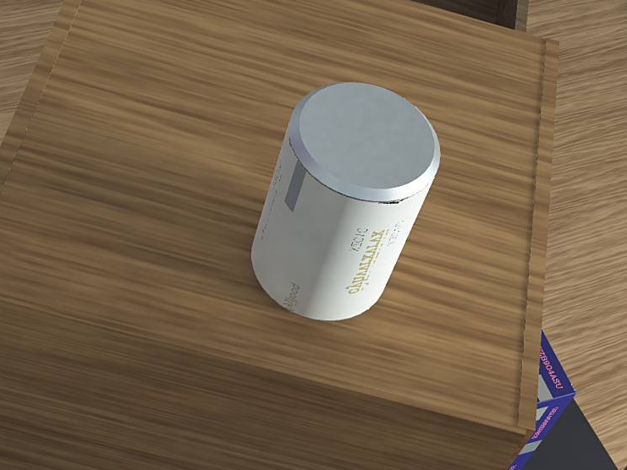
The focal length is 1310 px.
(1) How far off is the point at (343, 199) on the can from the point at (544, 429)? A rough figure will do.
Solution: 54cm
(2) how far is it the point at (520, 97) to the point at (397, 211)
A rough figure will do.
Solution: 24cm
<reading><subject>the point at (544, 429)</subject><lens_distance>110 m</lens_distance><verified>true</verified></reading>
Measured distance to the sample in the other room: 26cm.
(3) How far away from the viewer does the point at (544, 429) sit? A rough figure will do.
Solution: It looks closer to 107cm, so I'd double-check that 110 m.
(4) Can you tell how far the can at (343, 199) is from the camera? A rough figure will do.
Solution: 60cm
